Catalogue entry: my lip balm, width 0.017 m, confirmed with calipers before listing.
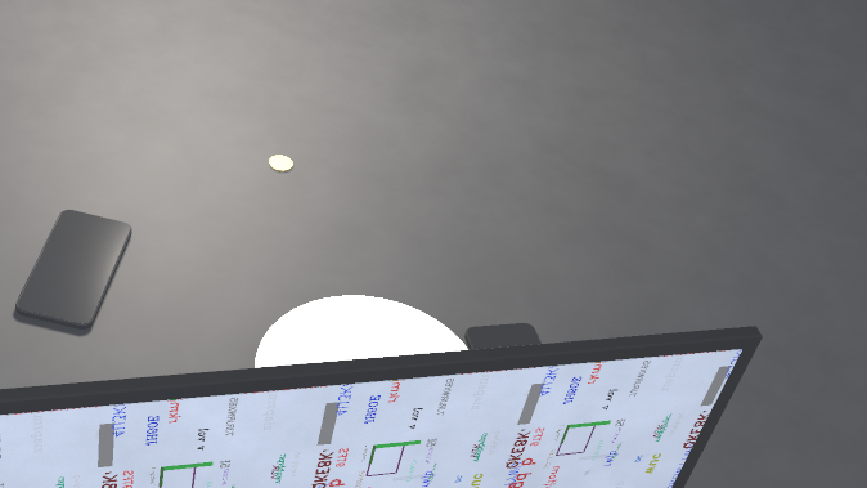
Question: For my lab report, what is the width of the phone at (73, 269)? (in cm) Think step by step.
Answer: Depth ≈ 139.0 cm
Edge pixels: (40, 254), (108, 284)
Span in pixels = √((108 - 40)² + (284 - 254)²) = 74 px
Focal length ≈ 1450 px
True span = depth × span in pixels / focal length = 139.0 × 74 / 1450 = 7.1 cm
